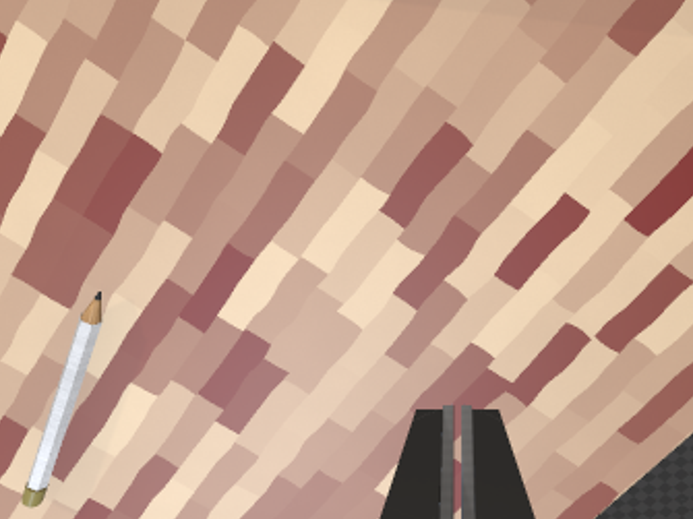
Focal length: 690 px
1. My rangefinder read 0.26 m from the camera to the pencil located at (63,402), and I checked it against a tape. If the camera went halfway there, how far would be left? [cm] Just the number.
13
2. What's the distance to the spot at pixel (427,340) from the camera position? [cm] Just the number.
23.1
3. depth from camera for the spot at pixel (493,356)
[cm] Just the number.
22.9
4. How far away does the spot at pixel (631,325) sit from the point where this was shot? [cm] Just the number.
21.4
